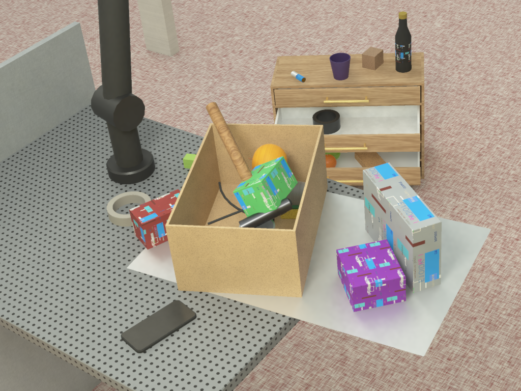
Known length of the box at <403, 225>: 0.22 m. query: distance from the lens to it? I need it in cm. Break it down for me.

Real span = 22.0 cm, as given
Endpoints: (362, 172), (440, 275)
Span in pixels = √((440 − 362)² + (275 − 172)²) = 129 px
Focal length ≈ 940 px
Depth = focal length × real span / span in pixels = 940 × 22.0 / 129 = 160.3 cm
